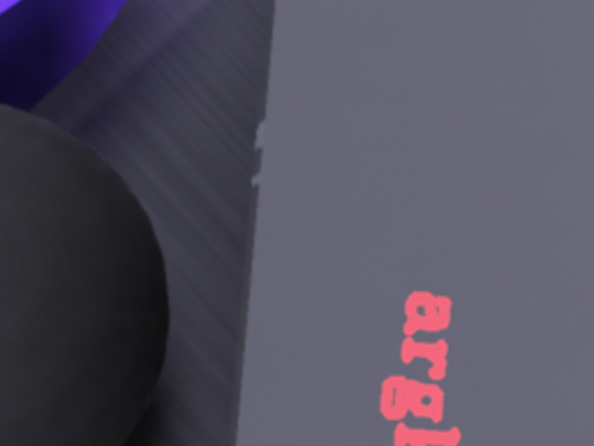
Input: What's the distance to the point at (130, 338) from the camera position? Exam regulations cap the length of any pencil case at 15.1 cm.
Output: Depth: 77 cm.
